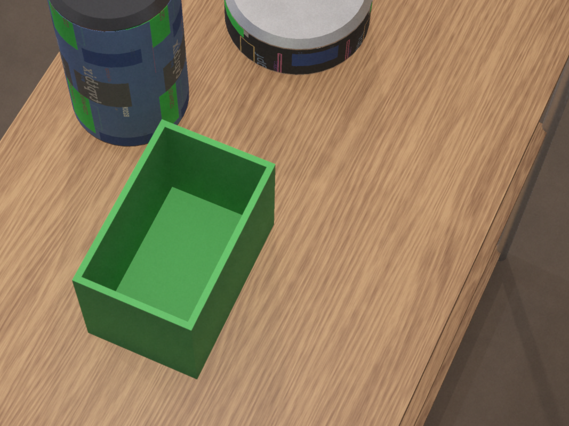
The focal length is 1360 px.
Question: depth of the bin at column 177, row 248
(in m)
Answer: 0.726 meters, roughly.

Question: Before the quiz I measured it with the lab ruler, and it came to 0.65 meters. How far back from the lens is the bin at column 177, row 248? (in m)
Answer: The depth is 0.65 meters.

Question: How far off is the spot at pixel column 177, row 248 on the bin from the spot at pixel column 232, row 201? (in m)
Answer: It comes to 0.035 meters.

